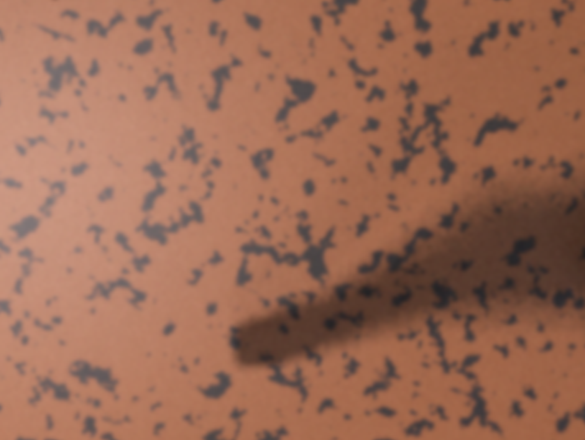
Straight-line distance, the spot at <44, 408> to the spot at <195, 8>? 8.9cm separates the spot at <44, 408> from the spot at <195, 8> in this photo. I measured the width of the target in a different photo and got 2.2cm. 8.9cm.
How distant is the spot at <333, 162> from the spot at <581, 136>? Approximately 5cm.
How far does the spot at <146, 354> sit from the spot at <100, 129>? Approximately 4.7cm.
